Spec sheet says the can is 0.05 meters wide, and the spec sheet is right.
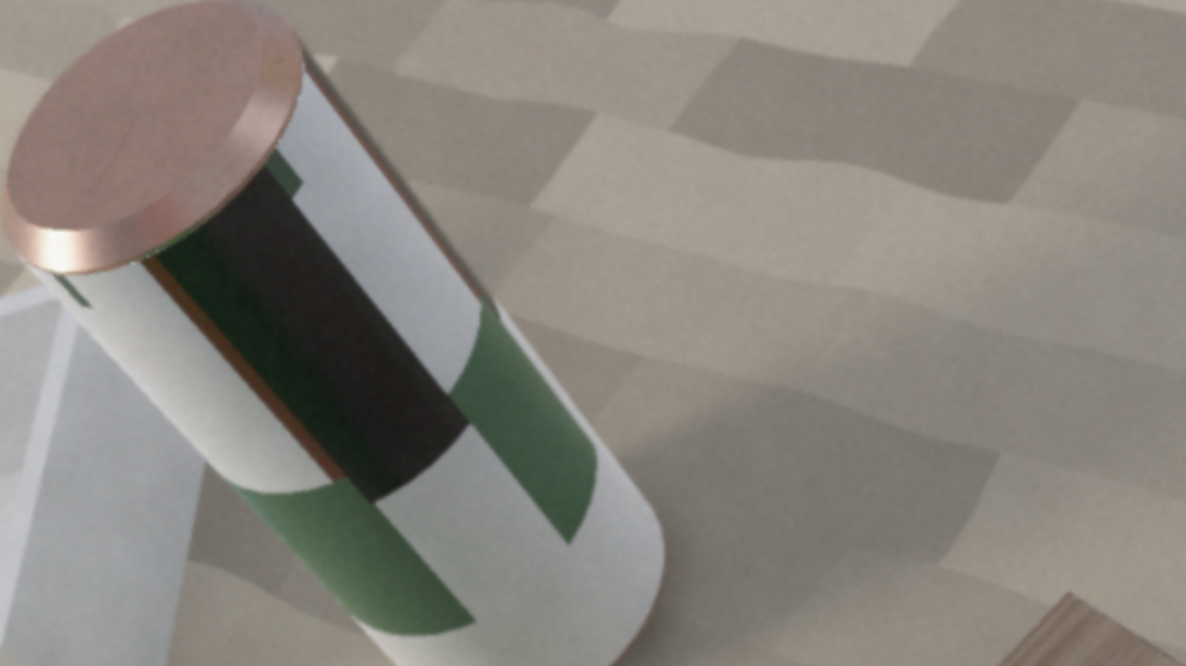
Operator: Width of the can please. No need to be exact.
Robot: 0.05 meters.
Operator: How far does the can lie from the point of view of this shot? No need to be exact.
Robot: 0.39 meters.
